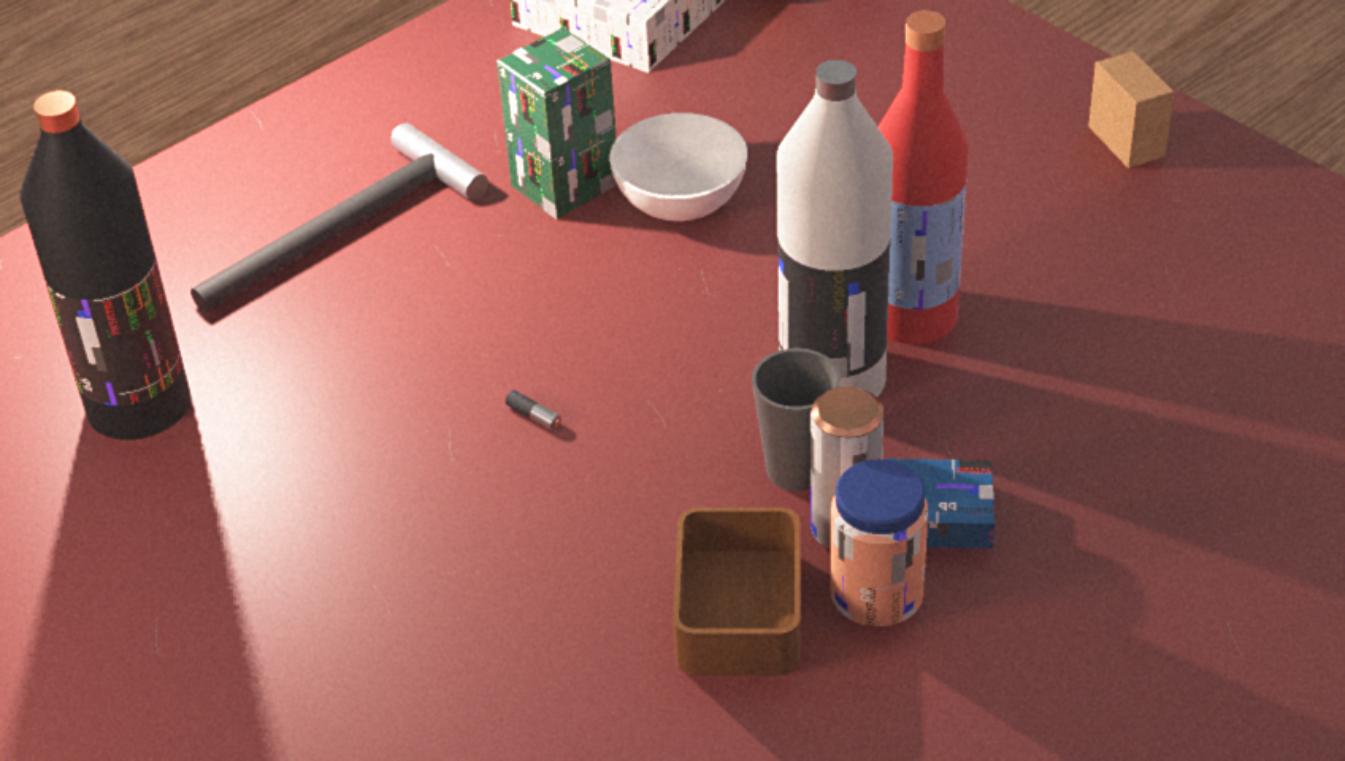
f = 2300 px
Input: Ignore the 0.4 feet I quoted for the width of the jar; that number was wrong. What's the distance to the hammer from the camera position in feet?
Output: 6.7 feet.
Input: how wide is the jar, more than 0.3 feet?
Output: No.
